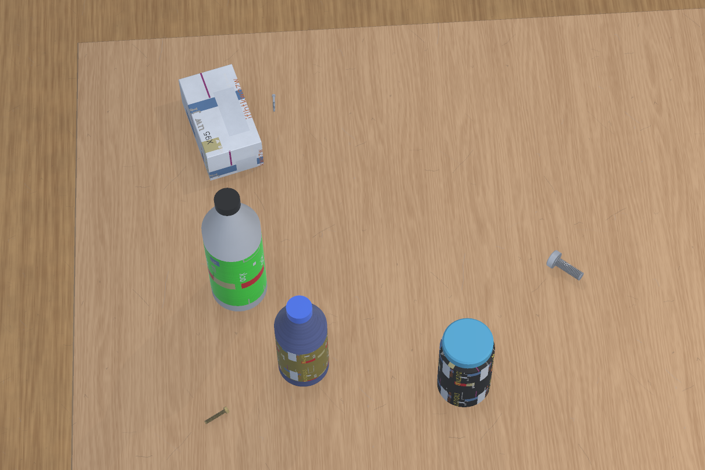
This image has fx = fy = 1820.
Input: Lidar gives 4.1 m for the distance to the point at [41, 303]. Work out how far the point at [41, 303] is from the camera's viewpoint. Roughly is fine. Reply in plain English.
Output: Relative to the camera, the point at [41, 303] sits at a depth of 4.1 m.
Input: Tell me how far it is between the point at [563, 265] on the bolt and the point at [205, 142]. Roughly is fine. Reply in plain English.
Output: Measured point to point, the point at [563, 265] on the bolt and the point at [205, 142] are 0.6 m apart.
